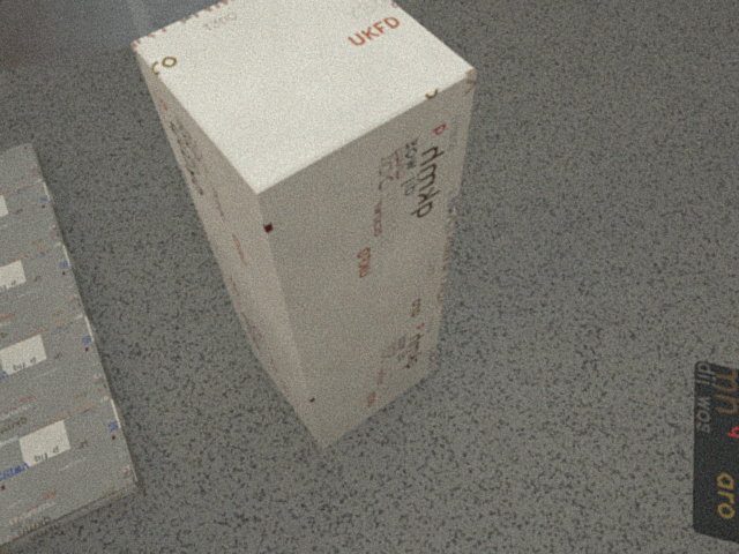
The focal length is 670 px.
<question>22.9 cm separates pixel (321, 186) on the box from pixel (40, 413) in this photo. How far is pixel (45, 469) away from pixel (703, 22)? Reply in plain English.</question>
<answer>I get 50.2 cm.</answer>
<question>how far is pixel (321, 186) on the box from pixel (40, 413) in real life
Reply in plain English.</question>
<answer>The stated value is 22.9 cm.</answer>
